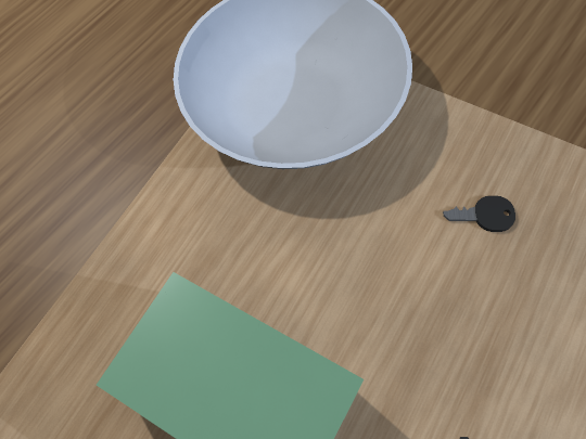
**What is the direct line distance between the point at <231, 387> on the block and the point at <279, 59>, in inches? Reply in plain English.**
The 3D distance between the point at <231, 387> on the block and the point at <279, 59> comes to 9 inches.

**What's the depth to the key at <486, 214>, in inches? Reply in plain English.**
Relative to the camera, the key at <486, 214> sits at a depth of 12 inches.

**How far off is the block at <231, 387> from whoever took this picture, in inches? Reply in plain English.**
The block at <231, 387> sits 9 inches from the camera.

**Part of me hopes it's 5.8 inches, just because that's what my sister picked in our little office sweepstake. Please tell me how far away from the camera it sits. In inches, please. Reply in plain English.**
The scene depth at the block at <231, 387> is 9 inches.

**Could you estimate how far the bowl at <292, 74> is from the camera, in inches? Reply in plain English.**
The distance from the camera to the bowl at <292, 74> is 13.9 inches.

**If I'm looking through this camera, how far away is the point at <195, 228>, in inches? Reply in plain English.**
The distance between the lens and the point at <195, 228> is 12.3 inches.

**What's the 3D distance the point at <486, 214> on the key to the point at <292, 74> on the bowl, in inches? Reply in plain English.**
From the point at <486, 214> on the key to the point at <292, 74> on the bowl it is 6.1 inches.

